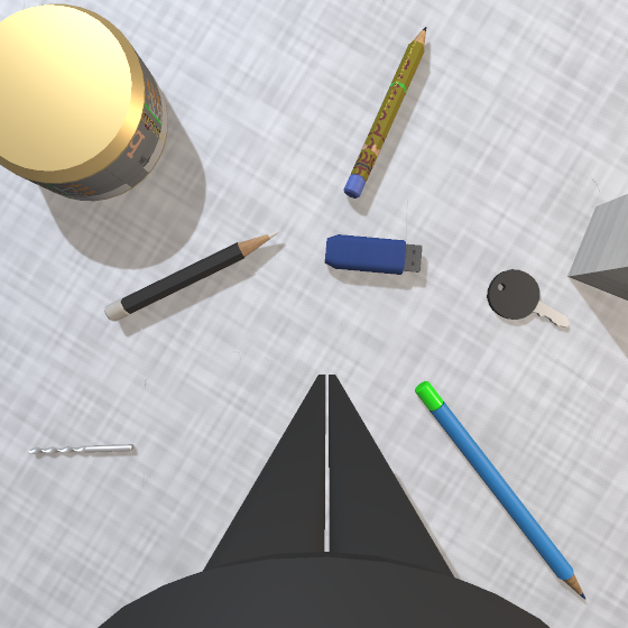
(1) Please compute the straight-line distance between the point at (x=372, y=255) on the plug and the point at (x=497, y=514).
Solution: approximately 15.5 centimeters
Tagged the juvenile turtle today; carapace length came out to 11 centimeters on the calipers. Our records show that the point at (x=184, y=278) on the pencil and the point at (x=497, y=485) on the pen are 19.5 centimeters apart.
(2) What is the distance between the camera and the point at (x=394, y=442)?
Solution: approximately 20 centimeters
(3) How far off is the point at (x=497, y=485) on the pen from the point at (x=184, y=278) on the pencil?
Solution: 19.5 centimeters
